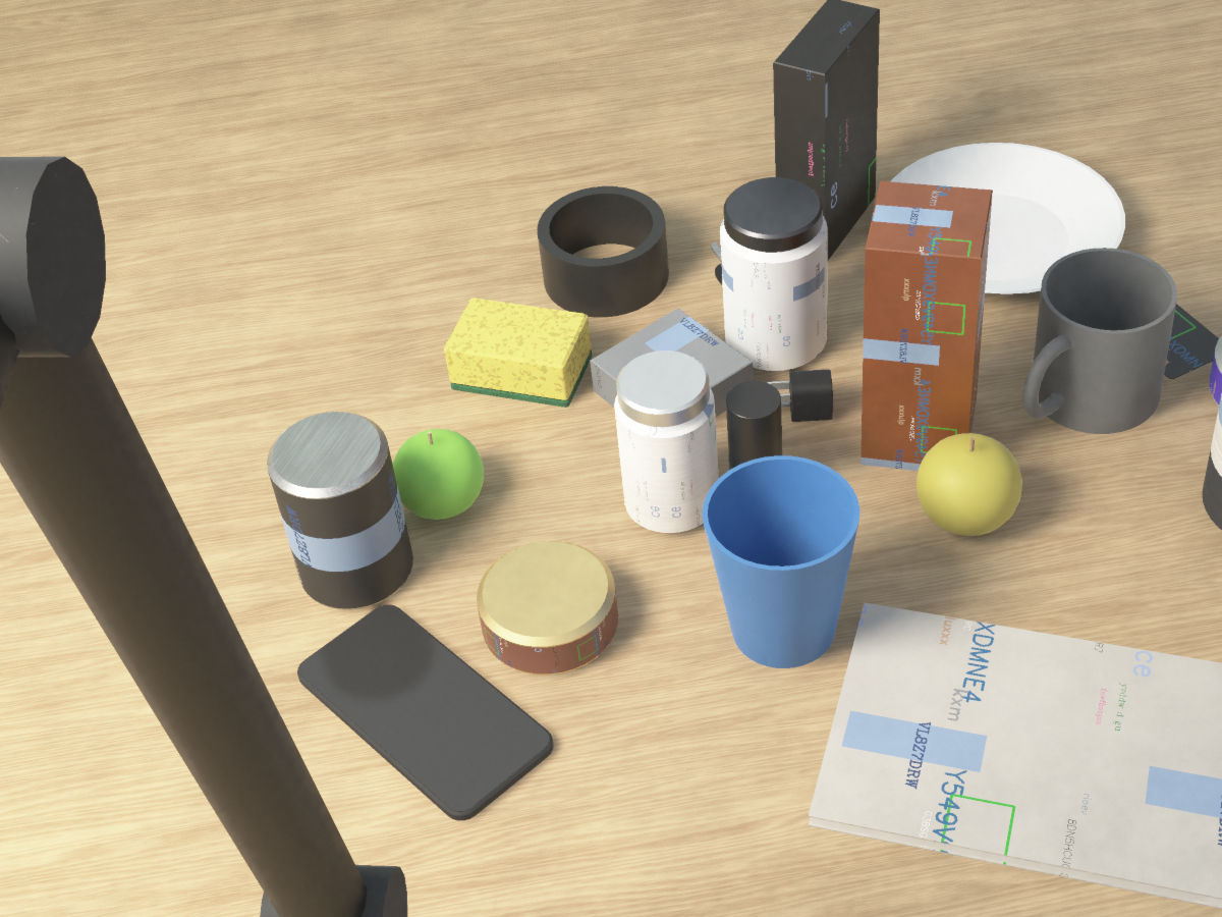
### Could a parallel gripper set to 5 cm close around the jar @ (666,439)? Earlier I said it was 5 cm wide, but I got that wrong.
nope

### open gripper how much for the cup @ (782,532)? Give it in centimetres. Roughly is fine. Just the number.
8

